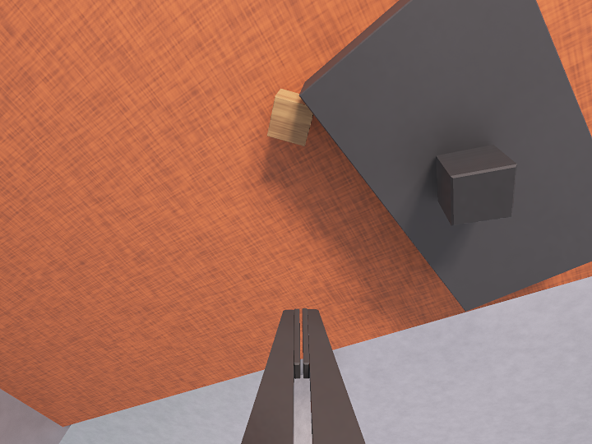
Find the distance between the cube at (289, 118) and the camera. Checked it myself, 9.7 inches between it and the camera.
9.7 inches
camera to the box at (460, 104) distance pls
8.2 inches
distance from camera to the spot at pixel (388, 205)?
9.9 inches
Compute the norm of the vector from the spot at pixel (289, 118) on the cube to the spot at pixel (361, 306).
9.3 inches
